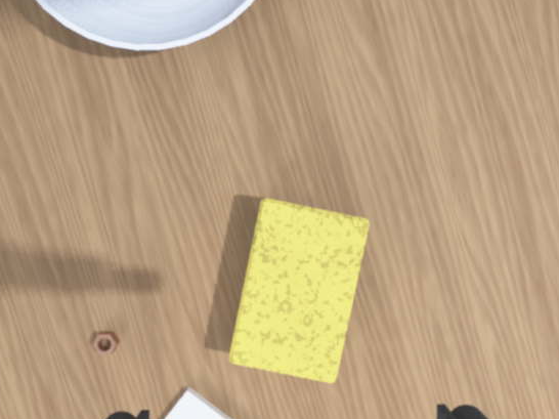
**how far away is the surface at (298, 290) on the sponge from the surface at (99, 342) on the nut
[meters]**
approx 0.132 meters

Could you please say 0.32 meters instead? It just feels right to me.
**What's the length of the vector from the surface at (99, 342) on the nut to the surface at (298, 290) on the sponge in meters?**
My estimate is 0.132 meters.

